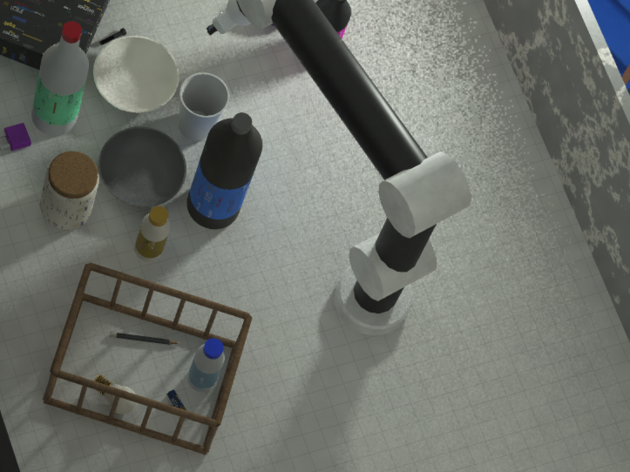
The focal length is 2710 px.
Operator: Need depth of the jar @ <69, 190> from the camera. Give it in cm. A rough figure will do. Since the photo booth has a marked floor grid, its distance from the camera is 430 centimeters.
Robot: 430 centimeters, as you mentioned.
